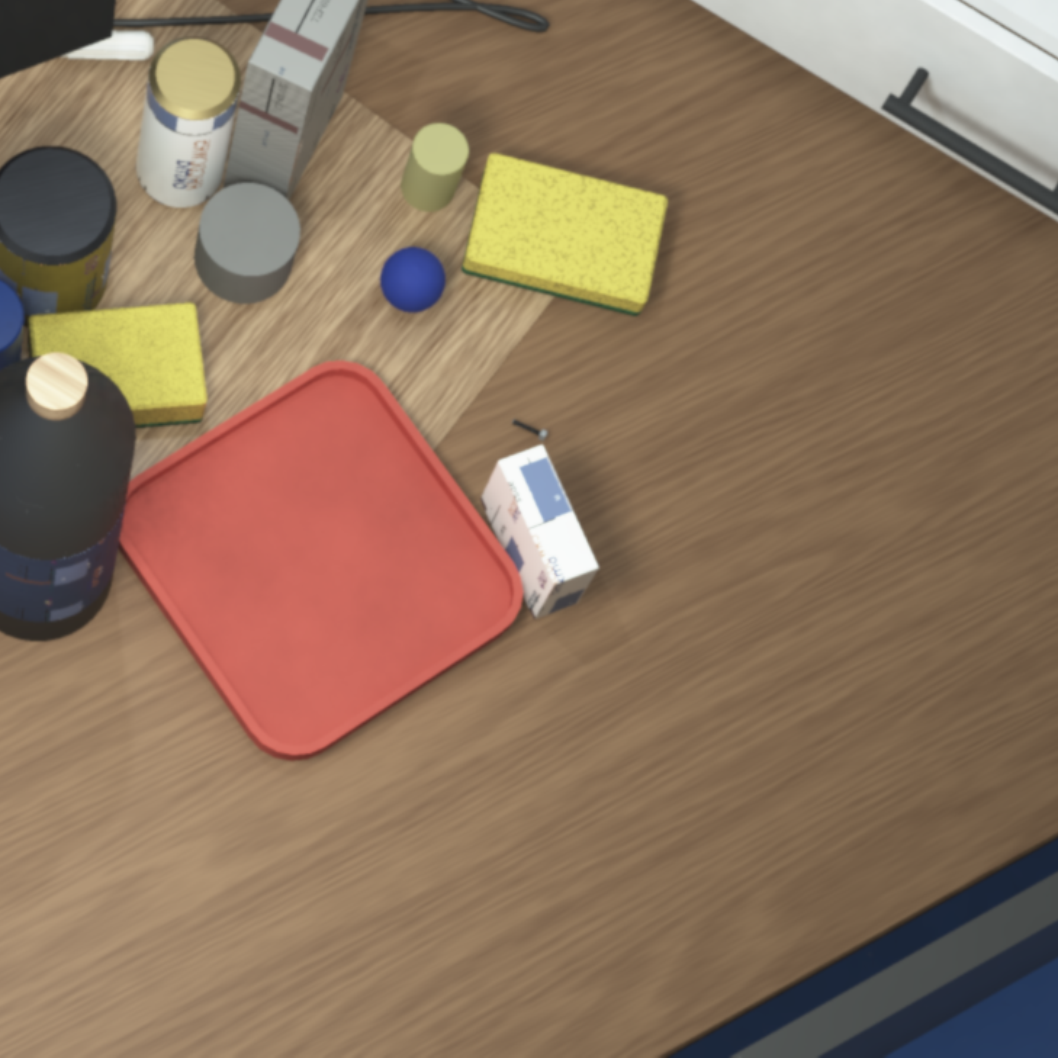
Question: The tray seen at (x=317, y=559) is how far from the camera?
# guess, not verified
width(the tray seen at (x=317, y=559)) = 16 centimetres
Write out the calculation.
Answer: Physical size ≈ 19.1 cm
Opposite edges: (187, 647), (445, 468)
Size in pixels = √((445 - 187)² + (647 - 468)²) = 314 px
Focal length ≈ 3480 px
Depth = focal length × physical size / size in pixels = 3480 × 19.1 / 314 = 211.7 cm
